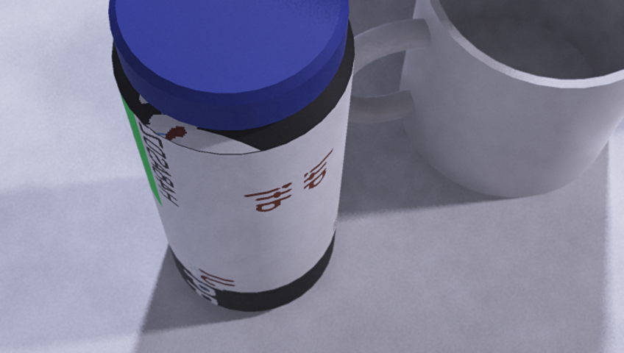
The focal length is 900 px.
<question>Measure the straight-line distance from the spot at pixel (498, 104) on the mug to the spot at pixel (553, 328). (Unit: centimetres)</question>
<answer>Close to 8.9 cm.</answer>
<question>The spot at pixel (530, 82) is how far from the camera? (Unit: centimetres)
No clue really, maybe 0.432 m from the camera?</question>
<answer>I'd estimate 27.8 cm.</answer>
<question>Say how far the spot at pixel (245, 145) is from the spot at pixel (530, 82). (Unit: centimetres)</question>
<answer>It comes to 10.9 cm.</answer>
